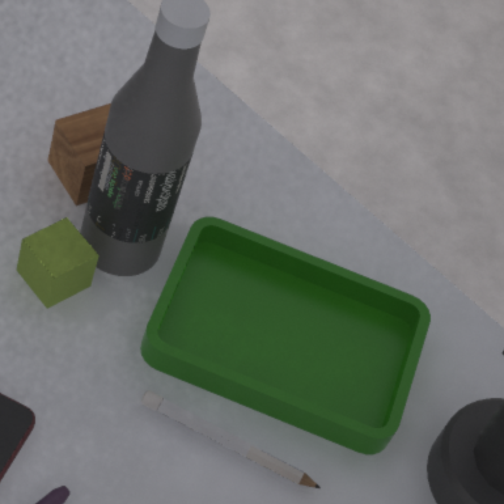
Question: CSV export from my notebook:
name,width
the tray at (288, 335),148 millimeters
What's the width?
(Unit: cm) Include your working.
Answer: True size = 14.8 cm (given)
There's nothing to calculate: the width is 14.8 cm.
